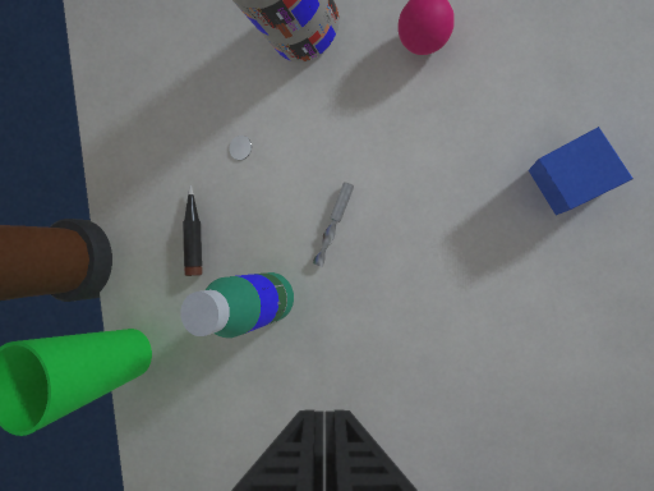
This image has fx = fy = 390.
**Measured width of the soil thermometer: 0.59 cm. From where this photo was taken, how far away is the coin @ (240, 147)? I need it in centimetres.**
Around 37.6 centimeters

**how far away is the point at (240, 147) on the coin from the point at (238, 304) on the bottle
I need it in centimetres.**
Around 16.9 centimeters

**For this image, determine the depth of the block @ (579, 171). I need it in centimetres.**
Around 25.5 centimeters

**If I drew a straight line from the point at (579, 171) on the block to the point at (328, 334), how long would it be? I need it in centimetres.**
Around 22.6 centimeters

